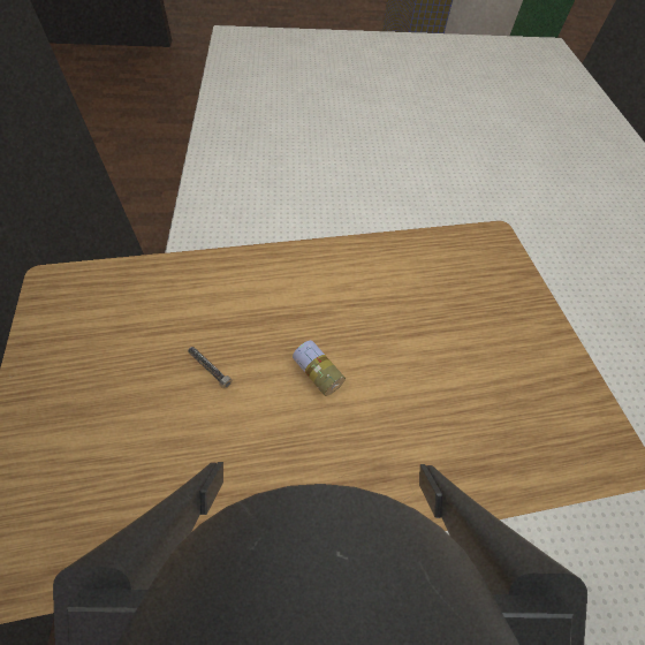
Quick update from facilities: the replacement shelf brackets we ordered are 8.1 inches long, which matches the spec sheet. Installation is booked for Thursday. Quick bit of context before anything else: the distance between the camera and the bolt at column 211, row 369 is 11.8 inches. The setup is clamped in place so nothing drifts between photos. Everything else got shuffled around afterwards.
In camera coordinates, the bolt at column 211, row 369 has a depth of 11.8 inches.
